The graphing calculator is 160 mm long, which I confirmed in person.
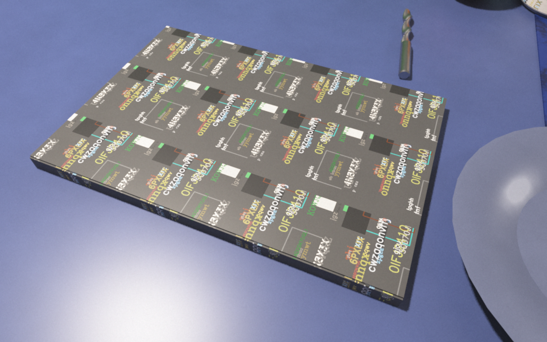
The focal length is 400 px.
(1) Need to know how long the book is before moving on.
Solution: It's 232 mm long.
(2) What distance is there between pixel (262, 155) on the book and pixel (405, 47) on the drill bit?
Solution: Straight line: 165 mm.
